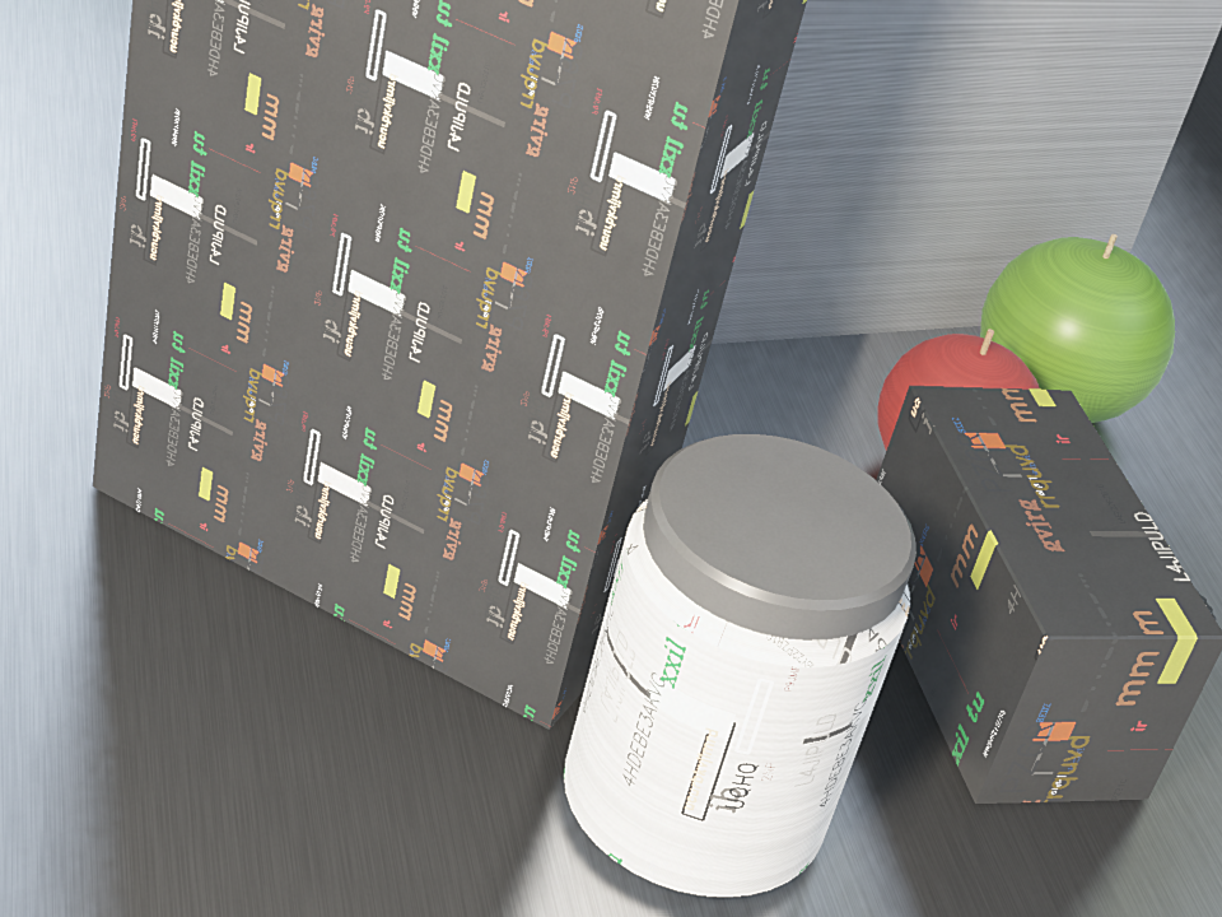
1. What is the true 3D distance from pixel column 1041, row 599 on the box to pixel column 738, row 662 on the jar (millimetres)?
136 mm
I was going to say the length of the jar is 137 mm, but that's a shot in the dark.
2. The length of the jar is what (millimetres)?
139 mm
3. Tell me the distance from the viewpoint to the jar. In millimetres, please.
620 mm
